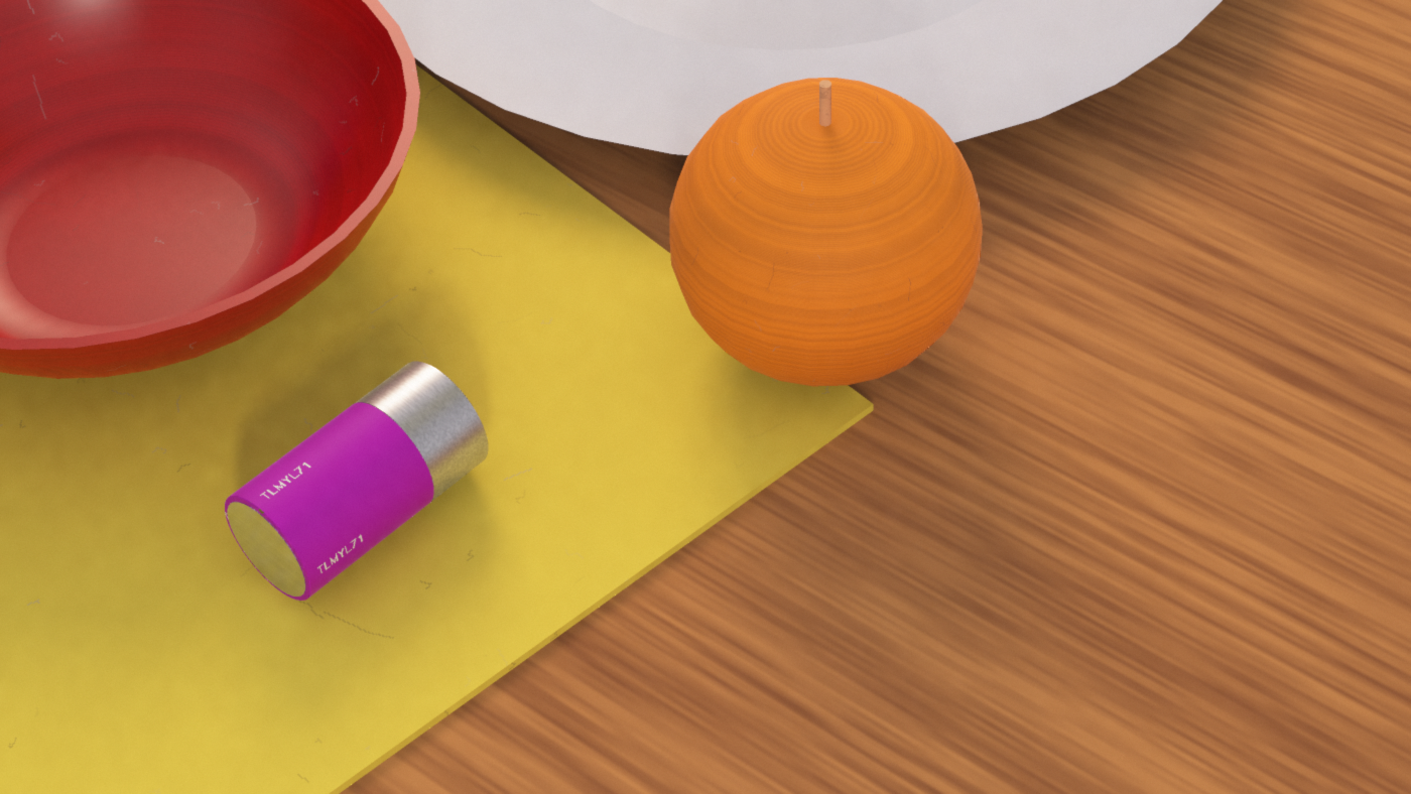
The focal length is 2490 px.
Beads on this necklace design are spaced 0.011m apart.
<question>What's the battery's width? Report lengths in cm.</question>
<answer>2.5</answer>
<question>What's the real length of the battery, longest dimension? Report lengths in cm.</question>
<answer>5.5</answer>
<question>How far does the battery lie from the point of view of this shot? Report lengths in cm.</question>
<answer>49.9</answer>
